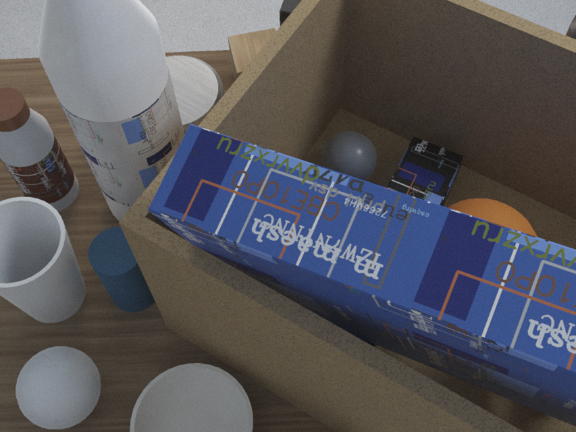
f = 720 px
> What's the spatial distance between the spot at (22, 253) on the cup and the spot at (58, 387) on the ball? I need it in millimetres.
121 mm
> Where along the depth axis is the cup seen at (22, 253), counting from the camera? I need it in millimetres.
550 mm
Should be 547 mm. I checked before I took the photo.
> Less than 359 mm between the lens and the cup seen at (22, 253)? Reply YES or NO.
NO
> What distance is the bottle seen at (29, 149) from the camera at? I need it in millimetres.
532 mm
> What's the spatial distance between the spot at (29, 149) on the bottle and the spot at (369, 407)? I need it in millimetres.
307 mm
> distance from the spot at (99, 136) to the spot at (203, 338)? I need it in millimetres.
158 mm
